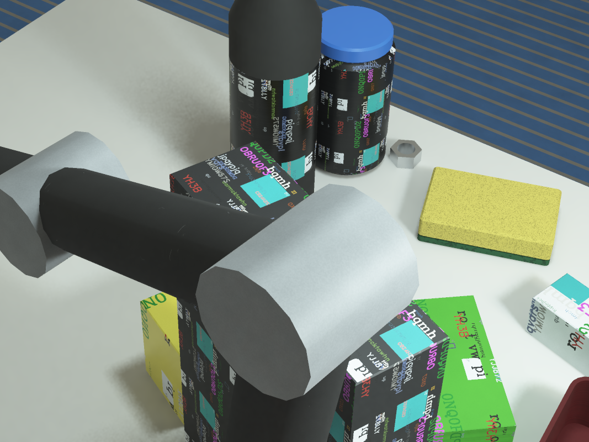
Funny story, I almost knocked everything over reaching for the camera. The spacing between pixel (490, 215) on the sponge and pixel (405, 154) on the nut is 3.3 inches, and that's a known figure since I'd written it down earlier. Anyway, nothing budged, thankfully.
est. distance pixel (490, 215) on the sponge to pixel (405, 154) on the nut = 3.3 inches.
